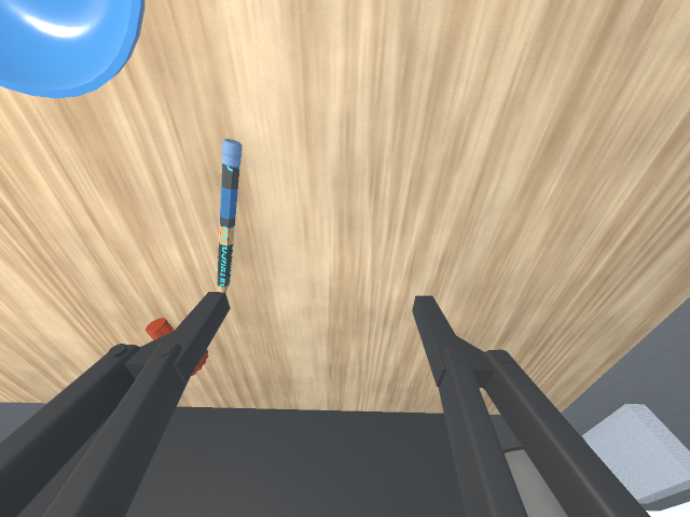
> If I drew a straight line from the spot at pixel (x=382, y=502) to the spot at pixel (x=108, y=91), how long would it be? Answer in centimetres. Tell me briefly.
Estimated: 63.3 cm.
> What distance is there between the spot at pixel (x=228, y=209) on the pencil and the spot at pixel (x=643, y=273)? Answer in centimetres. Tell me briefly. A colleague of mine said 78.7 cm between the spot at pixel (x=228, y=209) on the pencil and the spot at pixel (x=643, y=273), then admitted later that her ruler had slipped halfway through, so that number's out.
Approximately 31.8 cm.
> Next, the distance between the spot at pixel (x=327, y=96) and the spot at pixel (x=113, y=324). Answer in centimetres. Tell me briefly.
Roughly 28.3 cm.
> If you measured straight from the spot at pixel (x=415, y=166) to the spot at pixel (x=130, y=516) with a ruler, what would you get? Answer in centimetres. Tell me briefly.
About 68.7 cm.
